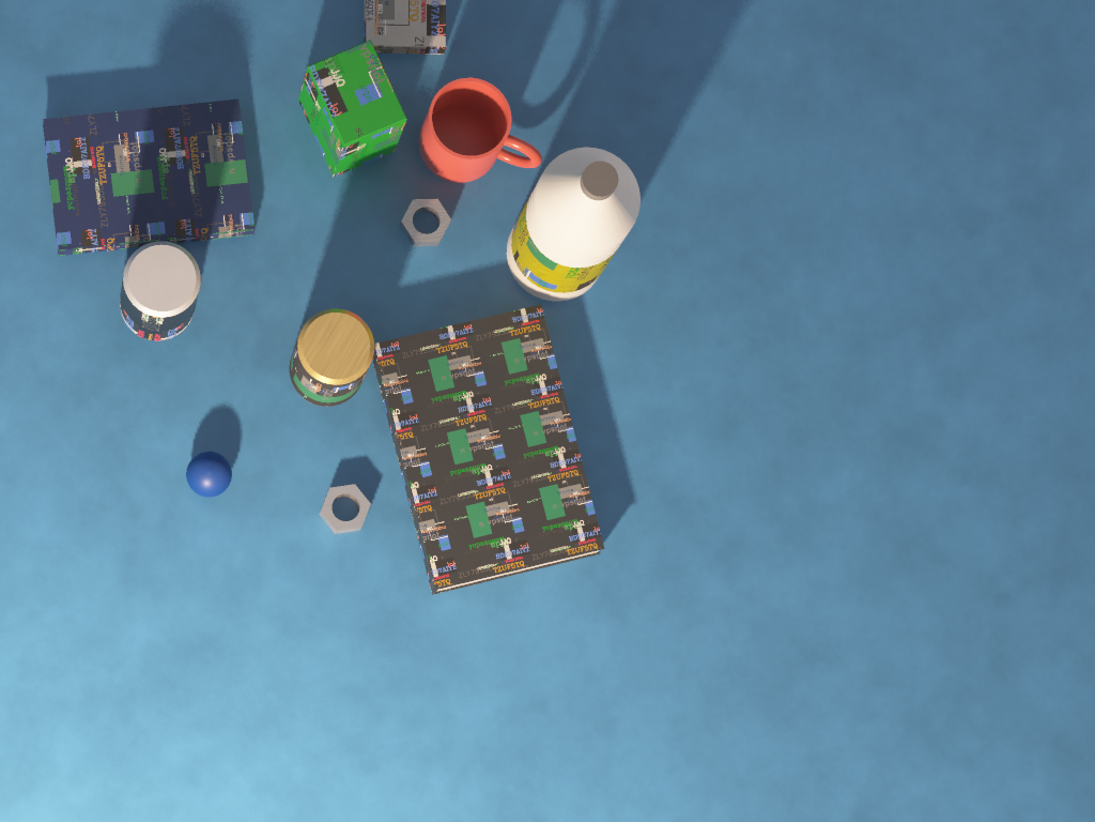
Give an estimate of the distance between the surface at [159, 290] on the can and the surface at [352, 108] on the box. The distance is about 0.23 m.
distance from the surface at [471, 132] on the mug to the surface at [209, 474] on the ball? Close to 0.39 m.
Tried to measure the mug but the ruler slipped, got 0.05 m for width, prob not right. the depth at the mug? 4.12 m from the camera.
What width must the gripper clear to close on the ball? That'd be about 0.04 m.
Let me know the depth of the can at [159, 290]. About 3.95 m from the camera.
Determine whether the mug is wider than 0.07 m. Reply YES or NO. YES.
